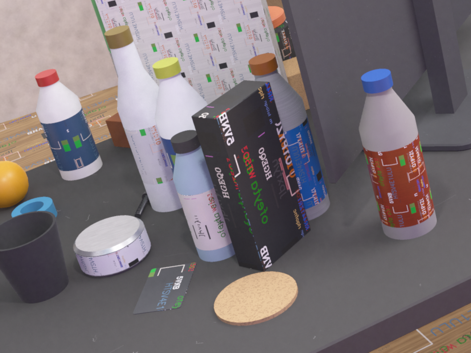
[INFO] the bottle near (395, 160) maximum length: 18.3 centimeters.
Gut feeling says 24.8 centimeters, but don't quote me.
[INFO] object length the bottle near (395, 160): 18.3 centimeters.
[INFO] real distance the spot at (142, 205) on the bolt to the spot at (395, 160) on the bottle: 38.8 centimeters.
